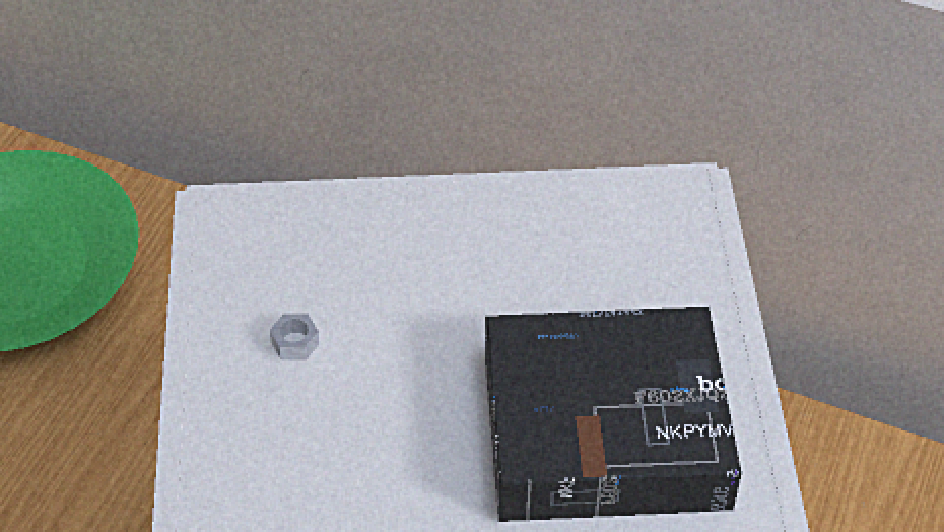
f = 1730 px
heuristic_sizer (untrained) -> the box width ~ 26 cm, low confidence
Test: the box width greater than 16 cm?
No.
